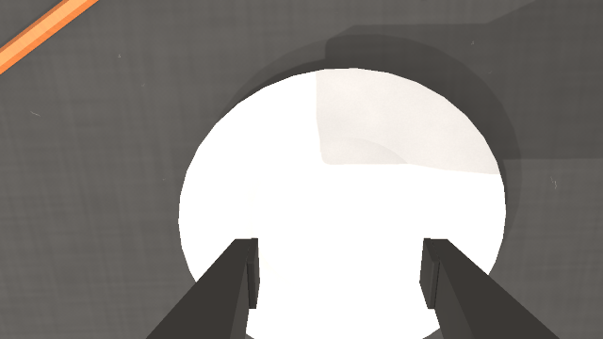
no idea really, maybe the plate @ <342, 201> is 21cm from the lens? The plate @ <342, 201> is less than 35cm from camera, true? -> Yes.
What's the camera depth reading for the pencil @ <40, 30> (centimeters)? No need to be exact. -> 23
